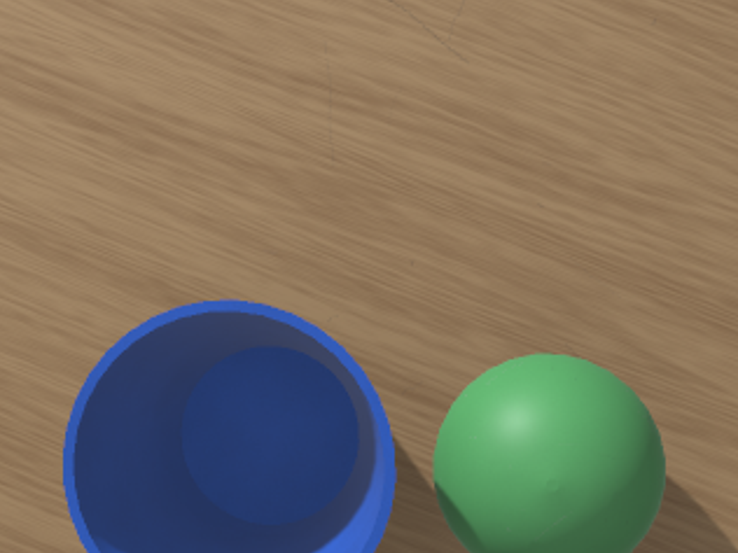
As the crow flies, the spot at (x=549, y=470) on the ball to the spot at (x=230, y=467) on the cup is 117 mm.
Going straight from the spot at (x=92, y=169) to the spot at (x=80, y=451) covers 113 mm.
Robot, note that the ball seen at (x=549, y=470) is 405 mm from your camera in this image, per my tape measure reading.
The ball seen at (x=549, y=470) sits 405 mm from the camera.
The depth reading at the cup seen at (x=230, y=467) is 475 mm.
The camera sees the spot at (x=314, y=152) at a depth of 476 mm.
